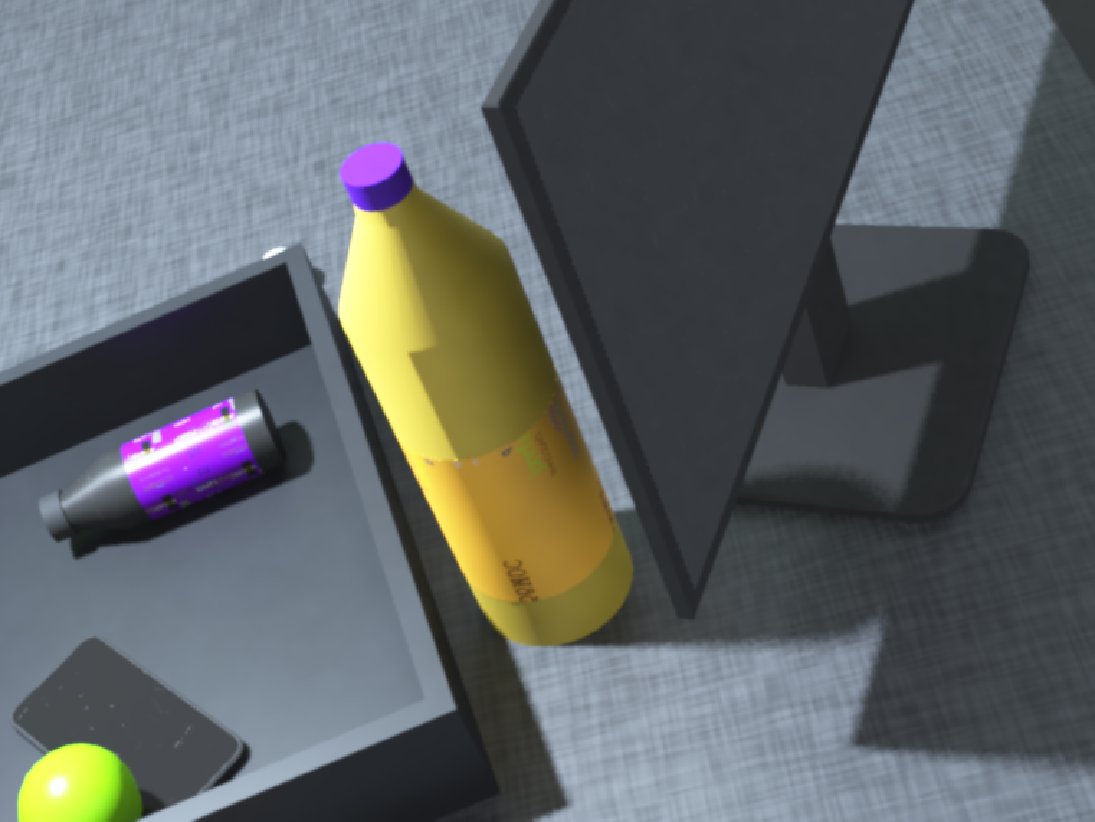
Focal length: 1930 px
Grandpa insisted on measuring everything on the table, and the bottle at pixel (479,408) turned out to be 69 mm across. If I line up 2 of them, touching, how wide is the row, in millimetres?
138 mm
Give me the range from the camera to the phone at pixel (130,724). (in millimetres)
approximately 884 mm
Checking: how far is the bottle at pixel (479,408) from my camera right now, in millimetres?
approximately 753 mm
